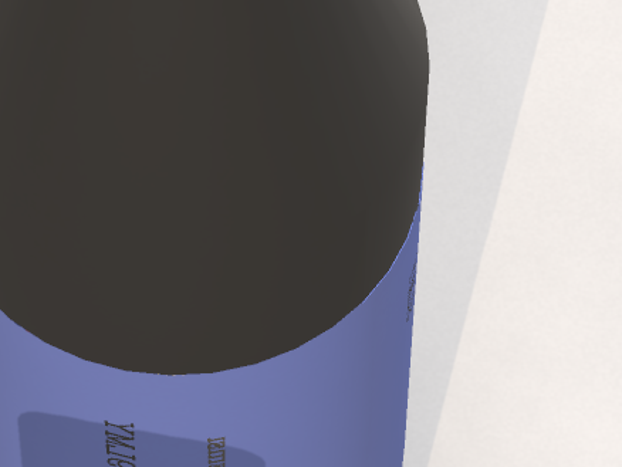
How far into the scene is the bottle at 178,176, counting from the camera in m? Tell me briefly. 0.504 metres or so.
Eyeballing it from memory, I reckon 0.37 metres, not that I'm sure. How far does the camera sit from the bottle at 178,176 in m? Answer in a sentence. It's 0.504 metres away.
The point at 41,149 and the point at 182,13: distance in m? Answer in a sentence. I'd say 0.028 metres.
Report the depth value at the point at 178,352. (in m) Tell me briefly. Close to 0.529 metres.
